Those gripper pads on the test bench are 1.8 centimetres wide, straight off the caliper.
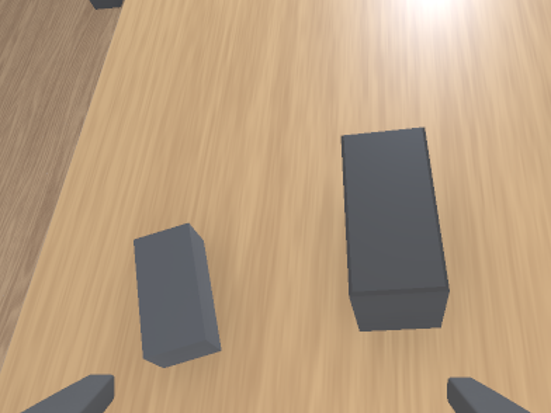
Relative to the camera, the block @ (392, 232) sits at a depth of 17 centimetres.
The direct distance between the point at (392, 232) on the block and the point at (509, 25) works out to 16 centimetres.
